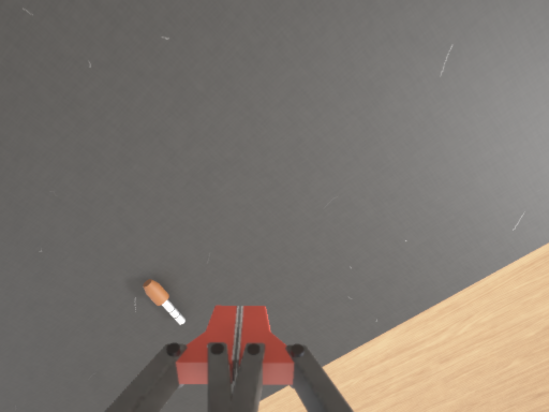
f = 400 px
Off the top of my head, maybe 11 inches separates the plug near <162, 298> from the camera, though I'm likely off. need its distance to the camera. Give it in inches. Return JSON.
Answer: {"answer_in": 12.5}
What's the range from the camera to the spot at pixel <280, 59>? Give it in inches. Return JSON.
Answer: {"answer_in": 9.1}
